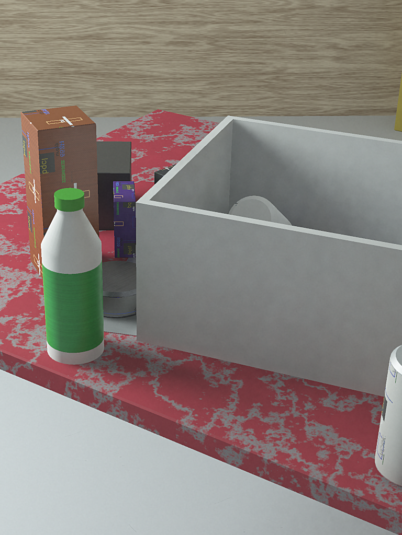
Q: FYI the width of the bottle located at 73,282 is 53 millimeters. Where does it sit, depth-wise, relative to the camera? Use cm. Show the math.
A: True size = 5.3 cm (given)
Opposite edges: (42, 277), (102, 275)
Size in pixels = √((102 − 42)² + (277 − 275)²) = 60 px
Focal length ≈ 920 px
Distance from the camera = focal length × true size ÷ size in pixels = 920 × 5.3 ÷ 60 = 81.3 cm
